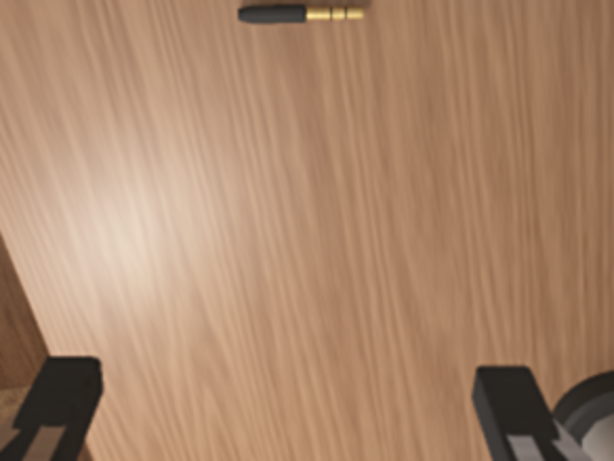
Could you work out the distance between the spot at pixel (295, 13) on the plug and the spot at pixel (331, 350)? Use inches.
8.6 inches

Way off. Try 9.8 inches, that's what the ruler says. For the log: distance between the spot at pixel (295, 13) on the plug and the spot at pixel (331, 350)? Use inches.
9.8 inches

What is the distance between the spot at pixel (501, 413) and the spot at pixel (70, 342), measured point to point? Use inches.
17.6 inches

